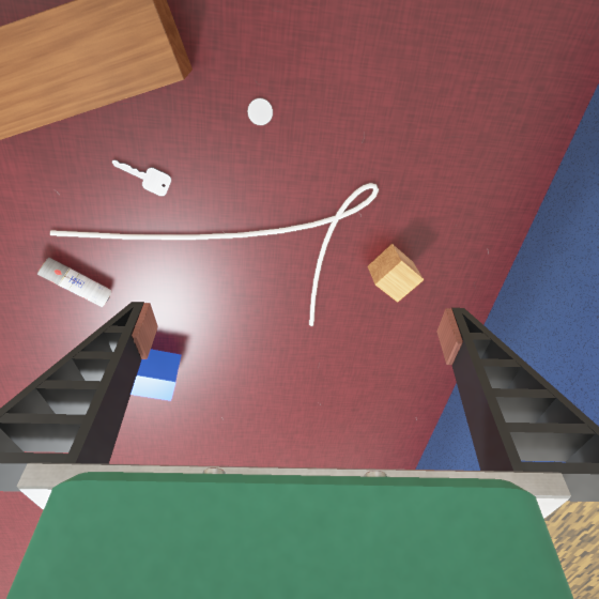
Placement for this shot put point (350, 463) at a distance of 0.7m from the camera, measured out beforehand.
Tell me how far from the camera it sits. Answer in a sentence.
The camera is 0.7m from point (350, 463).
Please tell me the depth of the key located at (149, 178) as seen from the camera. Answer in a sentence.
That's 0.391m.
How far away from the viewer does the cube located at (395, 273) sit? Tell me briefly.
Depth: 0.437m.
